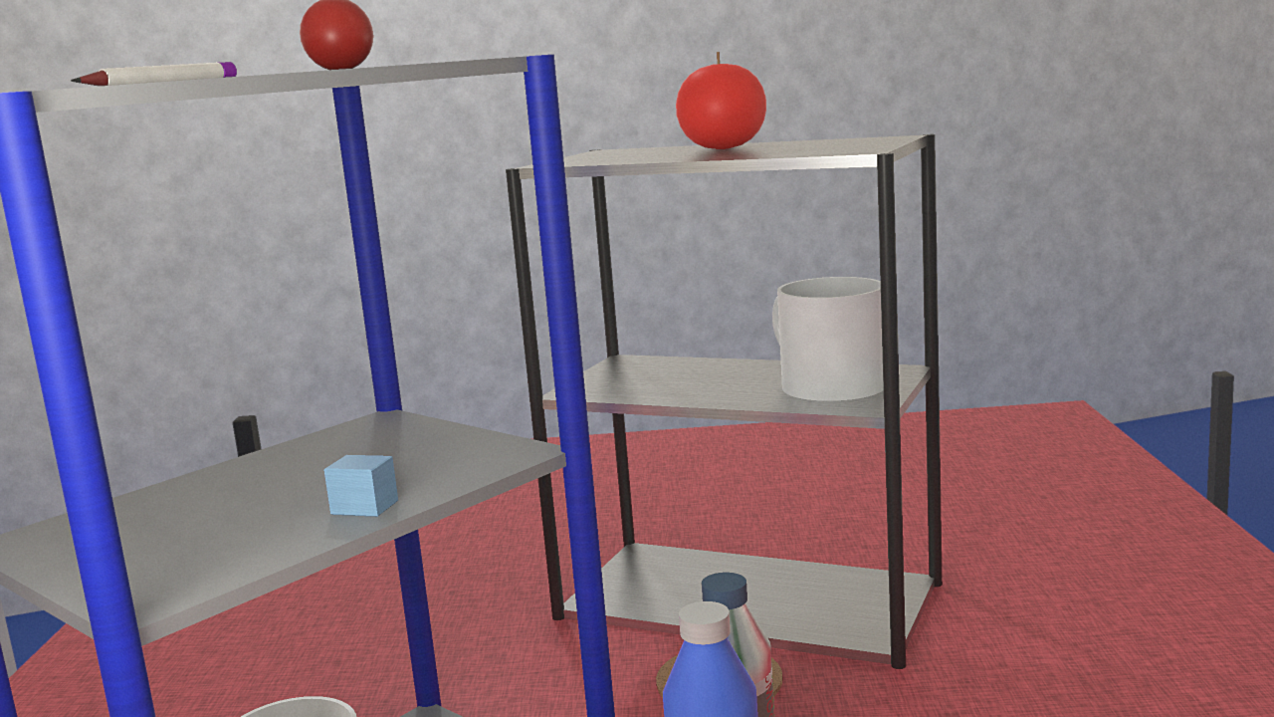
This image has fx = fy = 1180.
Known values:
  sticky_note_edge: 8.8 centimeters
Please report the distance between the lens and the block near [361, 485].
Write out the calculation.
Actual span ≈ 3.8 cm
Endpoints: (326, 485), (395, 485)
Span in pixels = 395 - 326 = 69 px
Depth = focal length · actual span / span in pixels = 1180 · 3.8 / 69 = 65.0 cm
